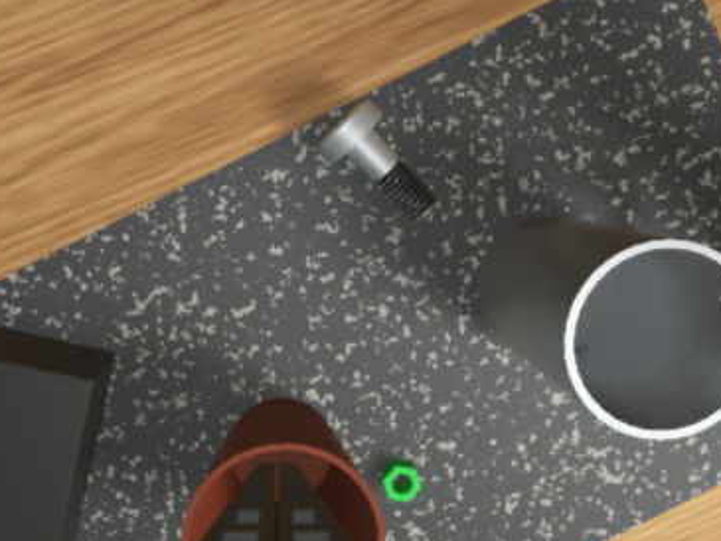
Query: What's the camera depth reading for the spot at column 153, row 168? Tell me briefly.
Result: Around 30.8 cm.
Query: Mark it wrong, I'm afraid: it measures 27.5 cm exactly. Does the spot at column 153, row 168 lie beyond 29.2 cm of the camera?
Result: No.
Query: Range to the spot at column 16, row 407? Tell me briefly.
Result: The depth is 24.8 cm.
